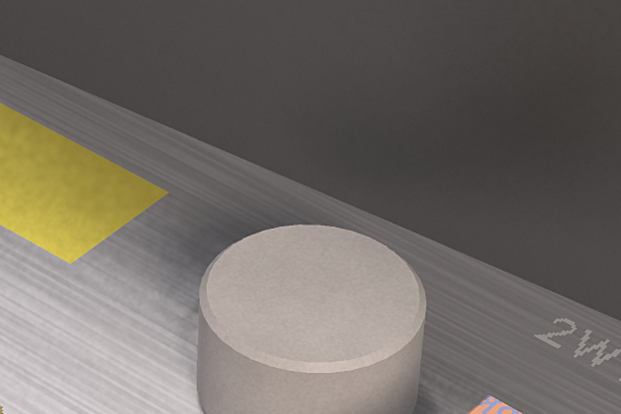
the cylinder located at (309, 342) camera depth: 0.52 meters
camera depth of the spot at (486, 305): 0.56 meters
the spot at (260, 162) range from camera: 0.6 meters
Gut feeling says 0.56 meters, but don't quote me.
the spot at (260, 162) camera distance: 0.6 meters
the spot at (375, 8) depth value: 0.56 meters
